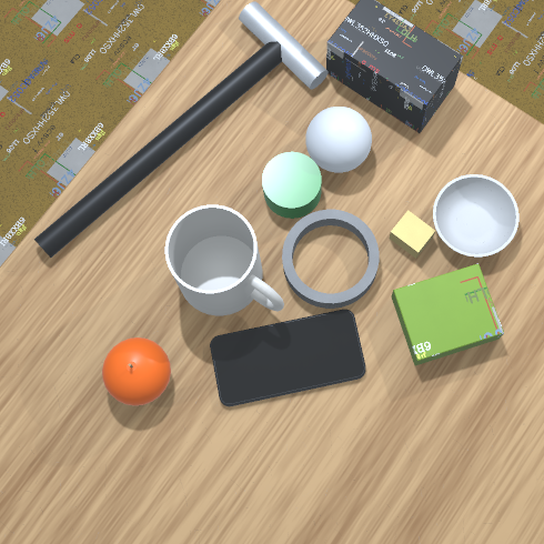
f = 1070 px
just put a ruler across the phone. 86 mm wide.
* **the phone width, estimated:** 86 mm
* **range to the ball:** 1321 mm
